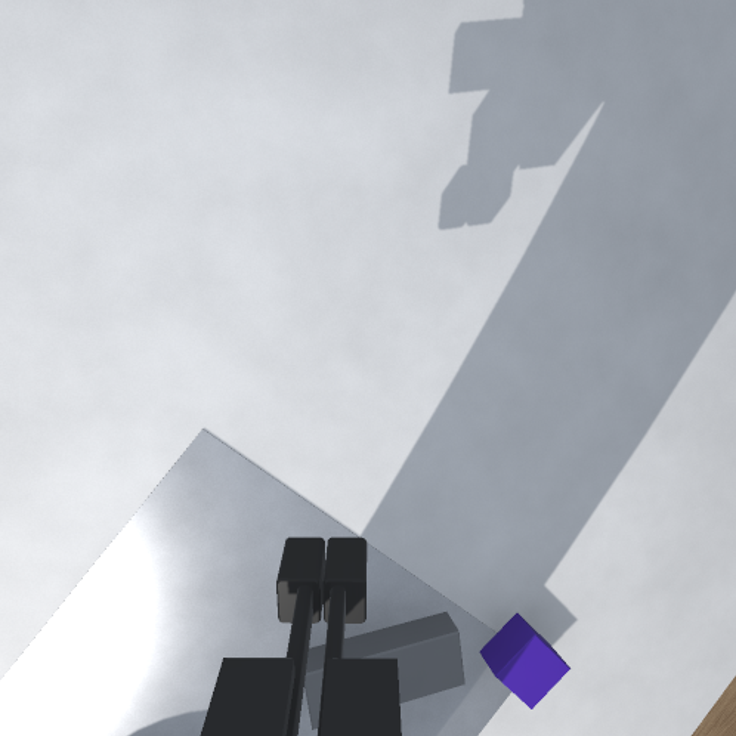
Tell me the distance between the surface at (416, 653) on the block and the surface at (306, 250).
20.7 centimetres
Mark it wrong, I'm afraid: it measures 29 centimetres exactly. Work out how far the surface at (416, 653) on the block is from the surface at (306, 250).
29 centimetres
